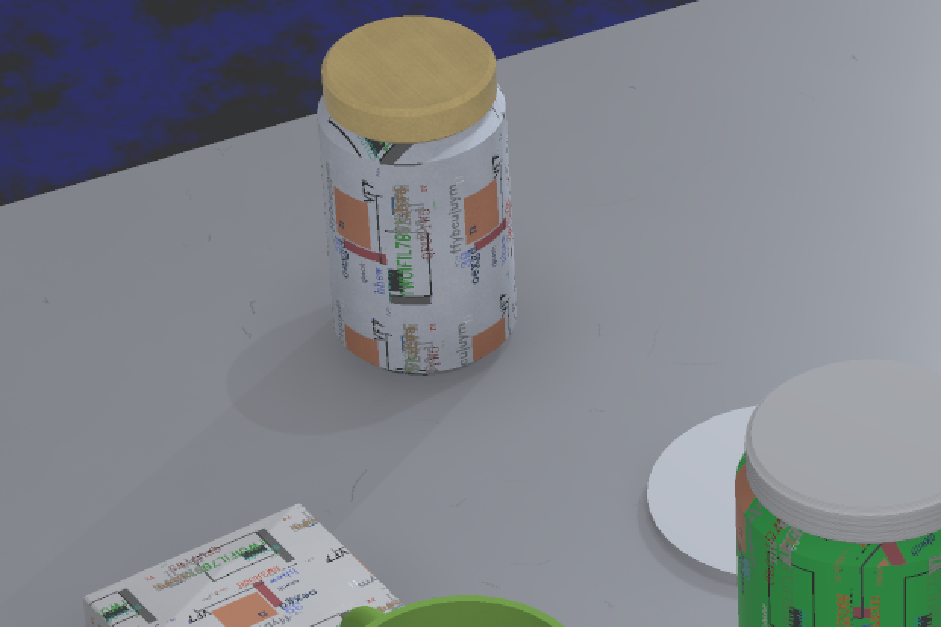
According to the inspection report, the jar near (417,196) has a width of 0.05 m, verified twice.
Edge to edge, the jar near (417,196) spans 0.05 m.
